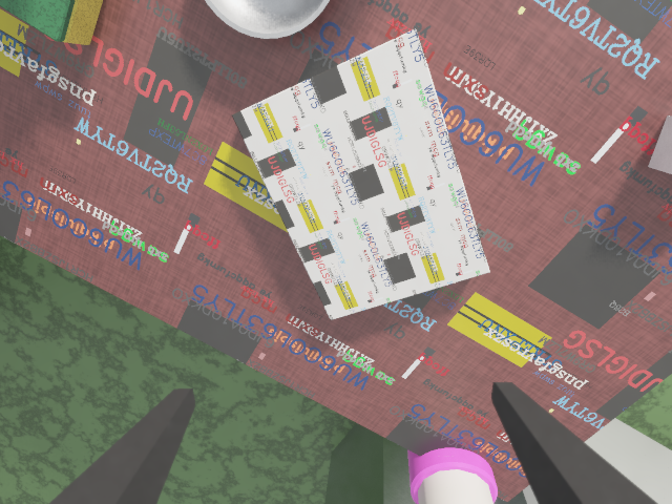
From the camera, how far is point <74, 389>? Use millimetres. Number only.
1466
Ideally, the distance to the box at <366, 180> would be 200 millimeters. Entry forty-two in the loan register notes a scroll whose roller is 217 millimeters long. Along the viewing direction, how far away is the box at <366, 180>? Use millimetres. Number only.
286
